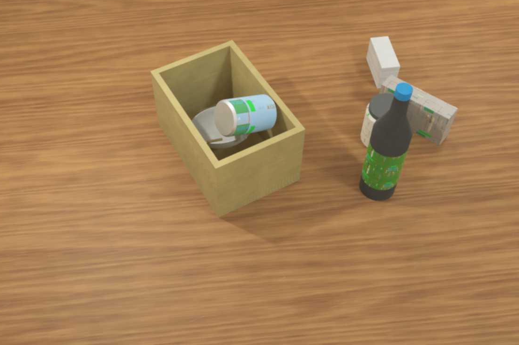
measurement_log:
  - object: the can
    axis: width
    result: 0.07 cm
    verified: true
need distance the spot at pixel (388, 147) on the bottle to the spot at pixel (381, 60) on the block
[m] 0.38 metres
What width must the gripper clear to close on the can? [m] Roughly 0.07 metres. The 0.07 cm figure must have the wrong number or unit.
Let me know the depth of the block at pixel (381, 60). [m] 1.53 metres
